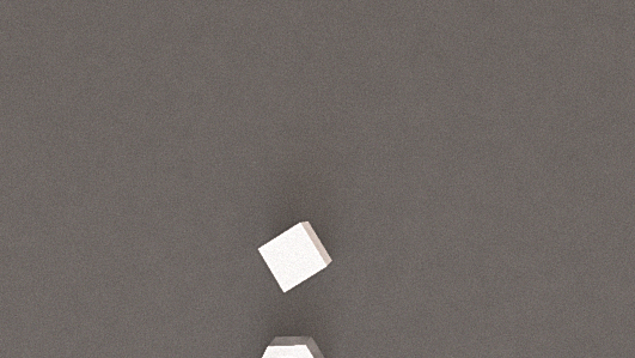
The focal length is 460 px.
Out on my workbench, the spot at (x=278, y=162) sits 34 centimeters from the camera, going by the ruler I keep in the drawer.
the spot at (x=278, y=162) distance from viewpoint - 34 centimeters
